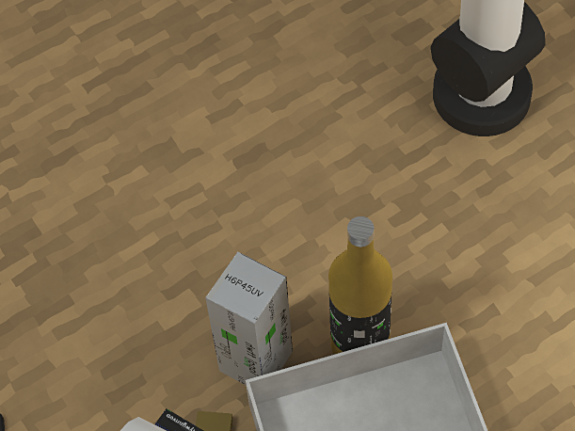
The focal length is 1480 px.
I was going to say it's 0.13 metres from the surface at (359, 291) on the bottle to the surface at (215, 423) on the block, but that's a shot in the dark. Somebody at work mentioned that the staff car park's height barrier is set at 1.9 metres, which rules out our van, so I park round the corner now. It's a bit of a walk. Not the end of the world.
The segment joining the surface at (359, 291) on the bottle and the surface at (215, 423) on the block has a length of 0.27 metres.
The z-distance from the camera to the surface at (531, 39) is 1.97 metres.
